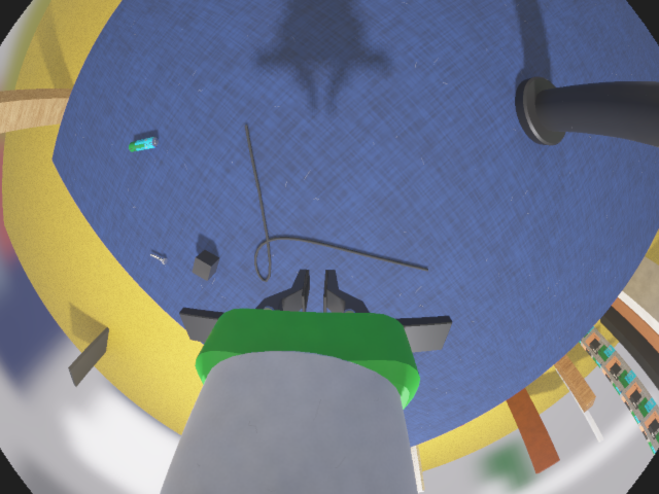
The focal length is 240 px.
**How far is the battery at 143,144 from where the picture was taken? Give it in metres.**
Maybe 0.224 m.

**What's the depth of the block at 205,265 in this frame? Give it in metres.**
Maybe 0.271 m.

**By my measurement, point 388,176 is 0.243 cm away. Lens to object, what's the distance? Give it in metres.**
That 0.243 cm doesn't fit this picture. I'd estimate 0.243 m.

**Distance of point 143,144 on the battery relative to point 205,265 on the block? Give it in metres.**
It comes to 0.182 m.

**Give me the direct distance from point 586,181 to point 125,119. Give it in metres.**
0.703 m

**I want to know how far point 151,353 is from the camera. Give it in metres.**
It's roughly 1.684 m from the lens.

